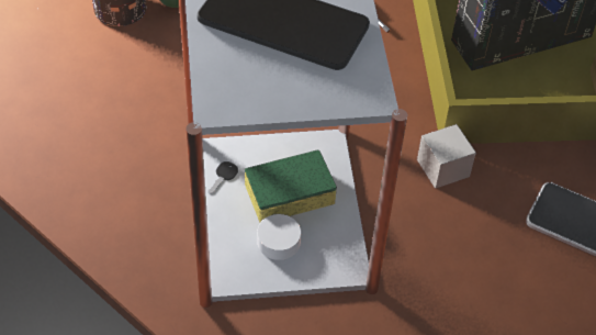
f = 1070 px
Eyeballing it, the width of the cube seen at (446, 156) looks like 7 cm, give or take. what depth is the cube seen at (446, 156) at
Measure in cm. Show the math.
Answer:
True size ≈ 6.9 cm
Edge pixels: (420, 164), (471, 147)
Apparent size = √((471 − 420)² + (164 − 147)²) = 54 px
Depth = focal length × true size / apparent size = 1070 × 6.9 / 54 = 136.7 cm
